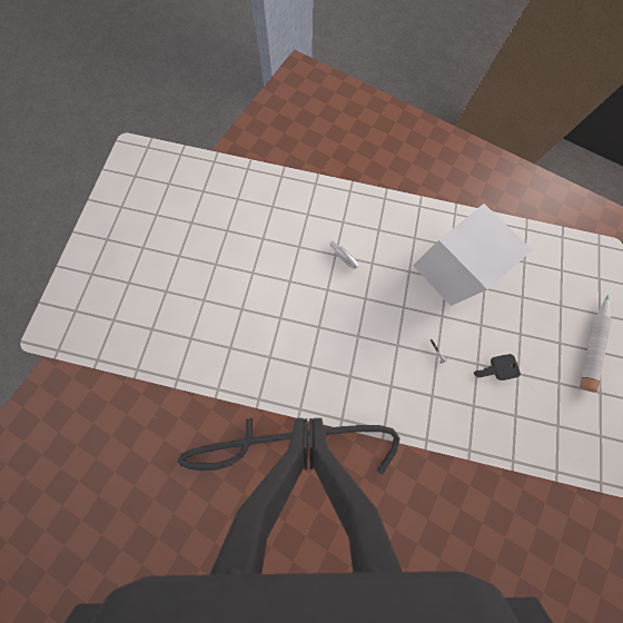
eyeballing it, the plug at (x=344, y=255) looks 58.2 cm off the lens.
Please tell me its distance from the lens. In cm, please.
I'd say 26.7 cm.
